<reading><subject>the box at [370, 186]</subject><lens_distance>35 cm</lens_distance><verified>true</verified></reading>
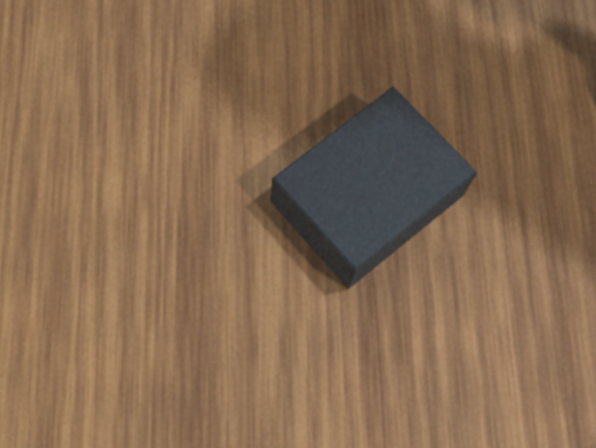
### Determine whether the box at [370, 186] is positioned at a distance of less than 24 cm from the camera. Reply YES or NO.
NO.

